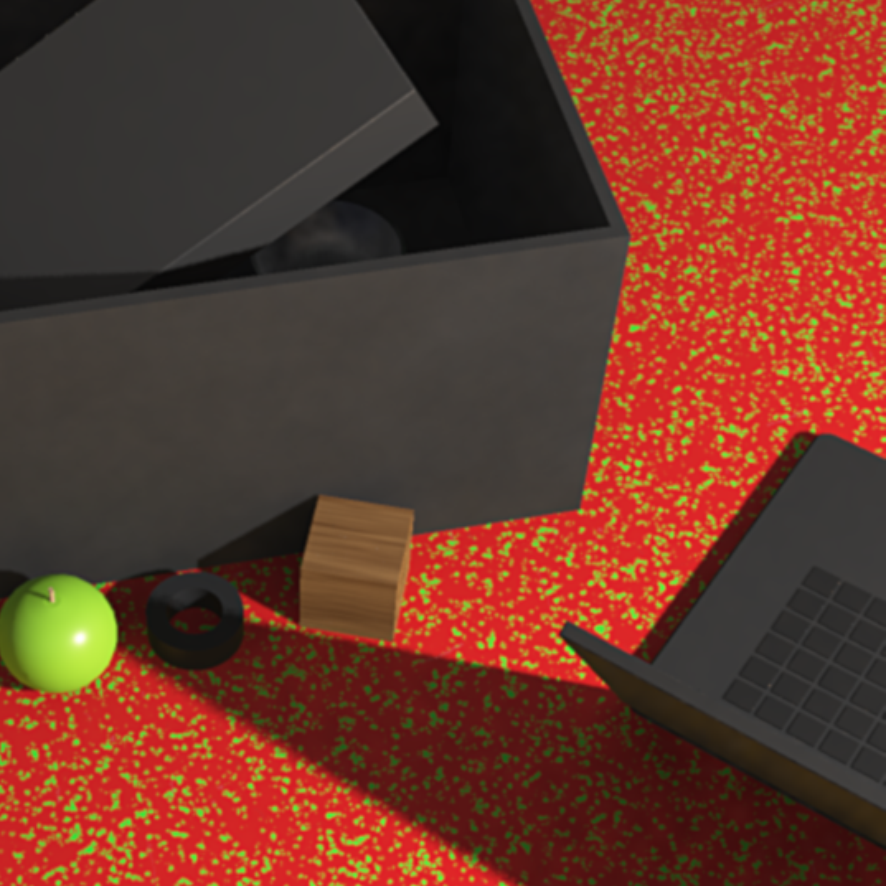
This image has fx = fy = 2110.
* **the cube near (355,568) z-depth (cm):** 115
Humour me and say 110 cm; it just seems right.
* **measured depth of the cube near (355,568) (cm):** 115
